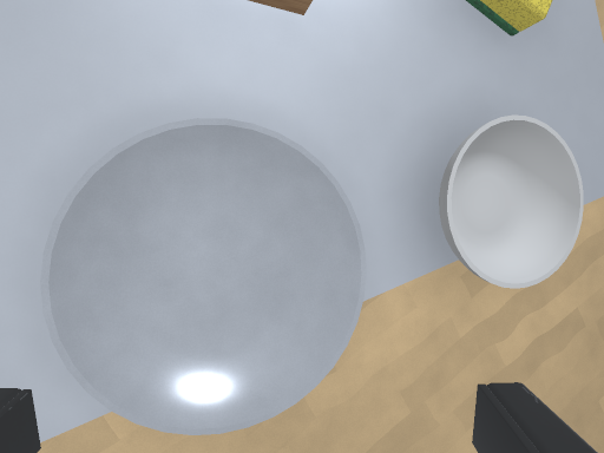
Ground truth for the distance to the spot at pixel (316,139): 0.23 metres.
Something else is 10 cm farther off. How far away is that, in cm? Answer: 33 cm
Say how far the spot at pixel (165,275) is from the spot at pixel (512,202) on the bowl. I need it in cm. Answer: about 23.5 cm
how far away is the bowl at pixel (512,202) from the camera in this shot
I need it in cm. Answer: about 27 cm
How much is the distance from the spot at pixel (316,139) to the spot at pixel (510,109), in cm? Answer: about 14.9 cm
